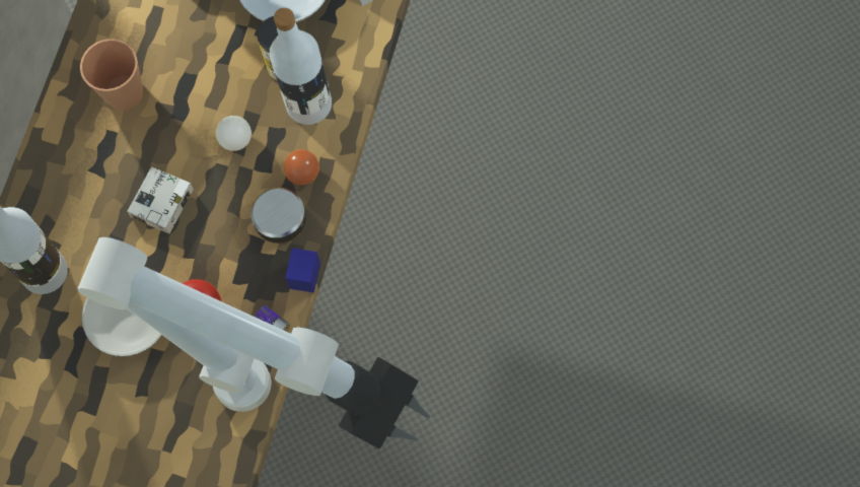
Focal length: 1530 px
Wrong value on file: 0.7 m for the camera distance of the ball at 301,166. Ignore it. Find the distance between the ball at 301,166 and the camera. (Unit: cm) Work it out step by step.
Real size ≈ 5.4 cm
Edges: (284, 166), (318, 166)
Size in pixels = 318 − 284 = 34 px
Distance from the camera = focal length × real size / size in pixels = 1530 × 5.4 / 34 = 243.0 cm
